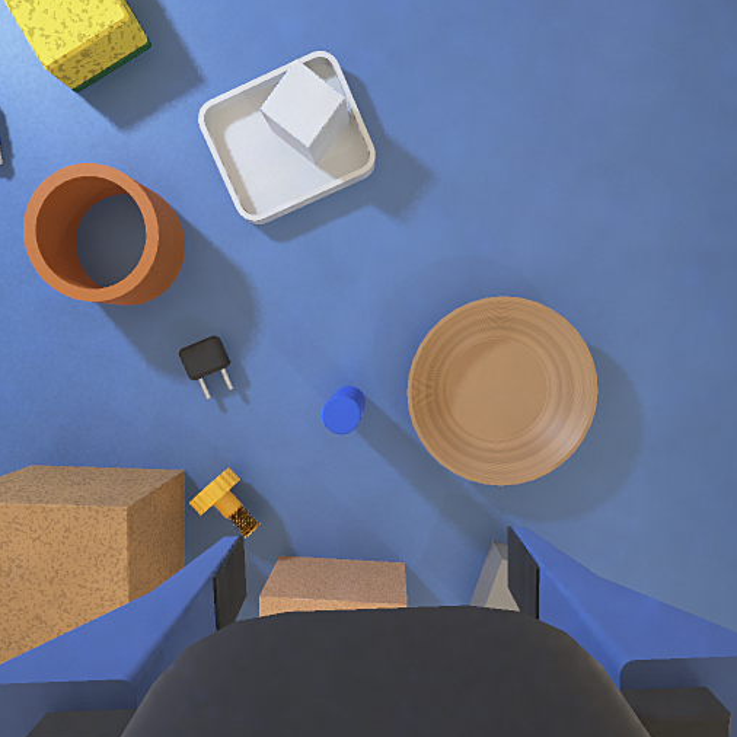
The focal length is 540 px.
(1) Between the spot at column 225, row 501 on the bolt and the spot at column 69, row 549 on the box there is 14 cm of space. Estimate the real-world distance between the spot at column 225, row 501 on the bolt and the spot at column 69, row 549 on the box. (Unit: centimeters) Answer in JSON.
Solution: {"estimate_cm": 14}
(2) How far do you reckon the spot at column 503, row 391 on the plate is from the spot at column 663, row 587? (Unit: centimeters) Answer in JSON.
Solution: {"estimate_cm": 27.8}
